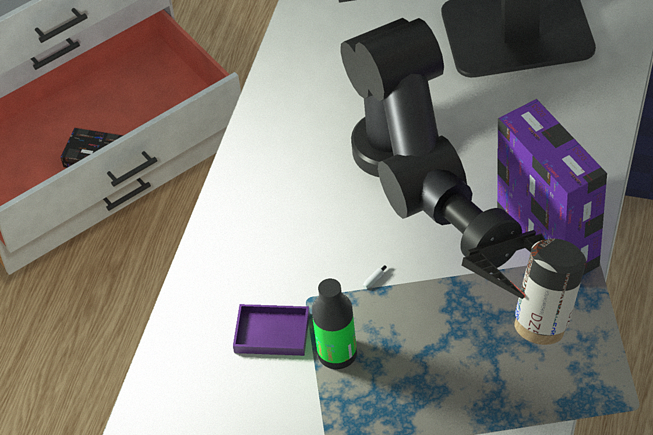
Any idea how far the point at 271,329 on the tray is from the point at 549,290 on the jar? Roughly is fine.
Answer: 0.4 m
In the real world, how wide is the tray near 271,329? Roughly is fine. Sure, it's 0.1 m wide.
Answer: 0.1 m
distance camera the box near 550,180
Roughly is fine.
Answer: 2.3 m
